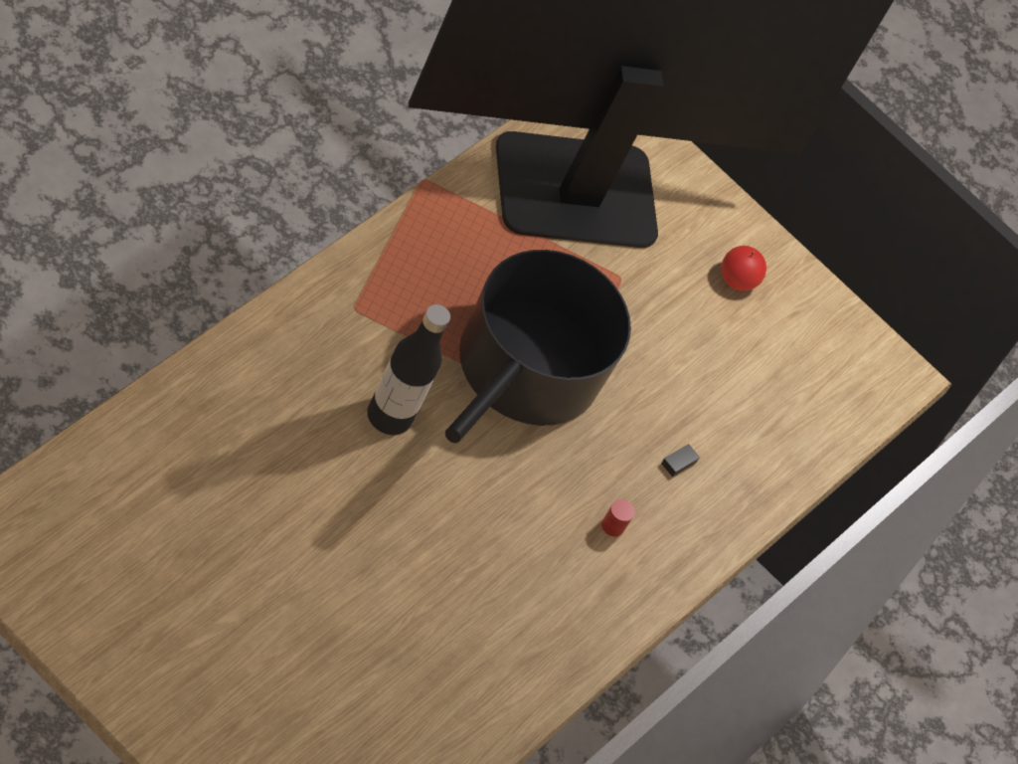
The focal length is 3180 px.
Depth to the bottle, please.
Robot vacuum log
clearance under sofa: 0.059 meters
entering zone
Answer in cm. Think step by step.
Physical span ~ 5.9 cm
Edges: (390, 358), (433, 379)
Apparent span = sqrt((433 - 390)**2 + (379 - 358)**2) = 48 px
Distance from the camera = focal length * physical span / apparent span = 3180 * 5.9 / 48 = 390.9 cm
